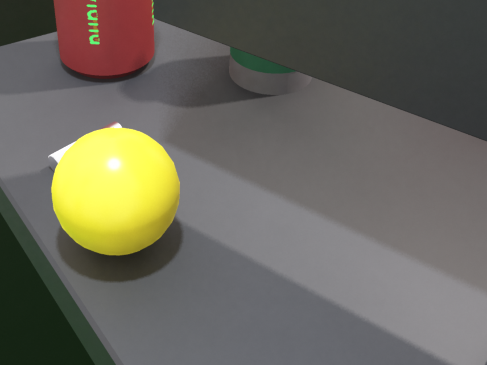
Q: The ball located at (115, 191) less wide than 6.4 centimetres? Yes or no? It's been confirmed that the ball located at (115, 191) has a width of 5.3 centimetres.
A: Yes.
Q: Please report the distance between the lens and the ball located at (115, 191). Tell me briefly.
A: Depth: 29.2 centimetres.
